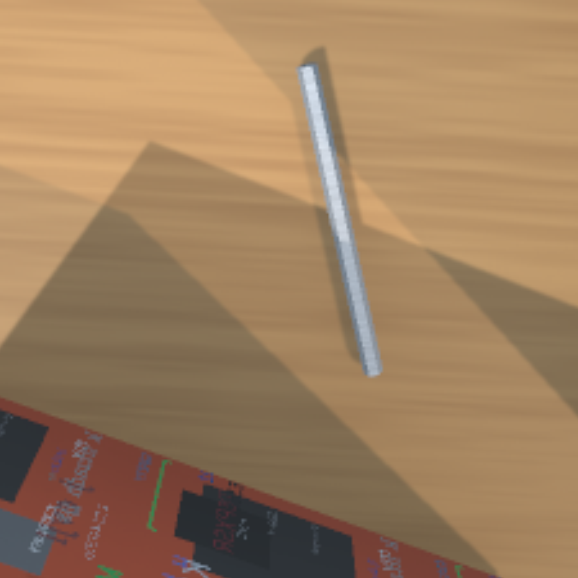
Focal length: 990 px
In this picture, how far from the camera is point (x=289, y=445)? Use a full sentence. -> The distance between the lens and point (x=289, y=445) is 174 mm.
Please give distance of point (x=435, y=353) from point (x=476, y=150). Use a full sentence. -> The straight-line distance between point (x=435, y=353) and point (x=476, y=150) is 35 mm.
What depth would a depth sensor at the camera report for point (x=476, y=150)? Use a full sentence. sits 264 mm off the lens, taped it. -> Point (x=476, y=150) has a depth from the camera of 264 mm.
